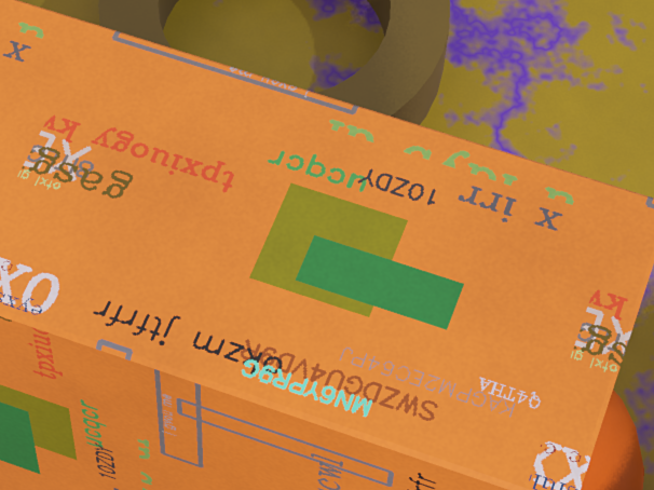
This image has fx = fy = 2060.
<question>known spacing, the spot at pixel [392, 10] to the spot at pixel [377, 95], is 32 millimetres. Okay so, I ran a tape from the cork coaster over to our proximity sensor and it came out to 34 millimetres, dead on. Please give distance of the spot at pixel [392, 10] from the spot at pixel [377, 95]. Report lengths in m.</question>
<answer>0.032 m</answer>
